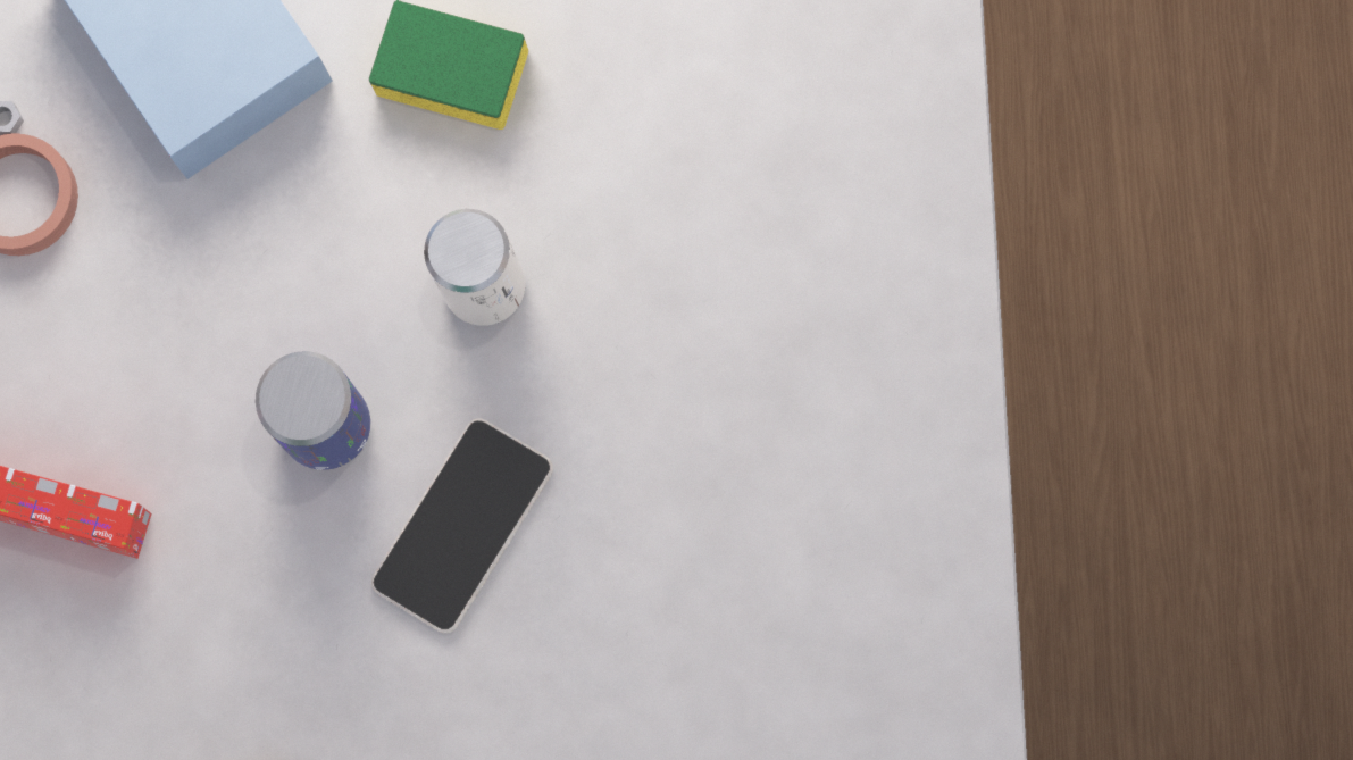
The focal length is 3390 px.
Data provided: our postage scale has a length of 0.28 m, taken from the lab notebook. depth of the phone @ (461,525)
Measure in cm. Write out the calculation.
Physical size ≈ 16.1 cm
Edge pixels: (407, 613), (516, 438)
Size in the image = √((516 - 407)² + (613 - 438)²) = 206 px
Distance = focal length · physical size / size in the image = 3390 · 16.1 / 206 = 264.9 cm
